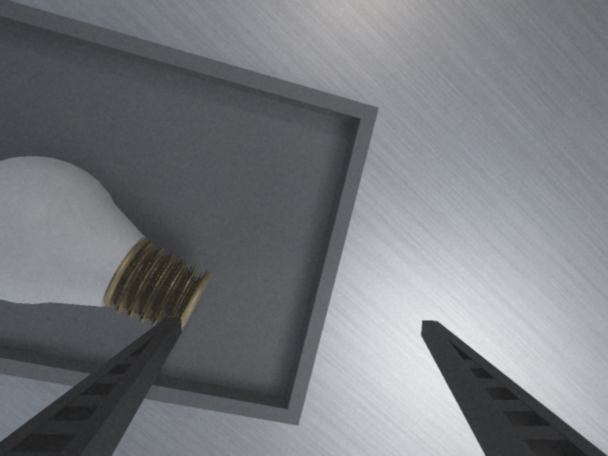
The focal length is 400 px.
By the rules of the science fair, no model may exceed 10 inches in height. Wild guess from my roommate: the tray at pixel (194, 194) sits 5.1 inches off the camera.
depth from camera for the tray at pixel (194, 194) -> Around 6.3 inches.
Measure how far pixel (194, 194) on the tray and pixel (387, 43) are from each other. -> Around 3.9 inches.
